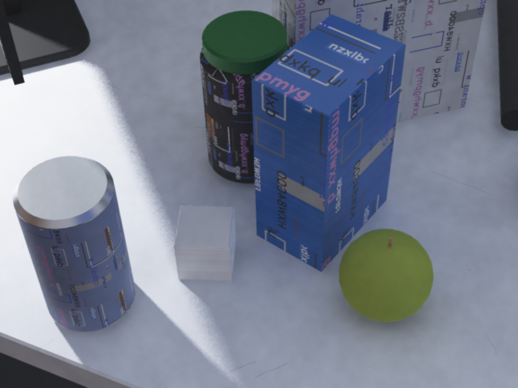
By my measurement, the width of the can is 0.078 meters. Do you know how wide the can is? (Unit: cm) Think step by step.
True span ≈ 7.8 cm (your figure)
Answer: 7.8 cm
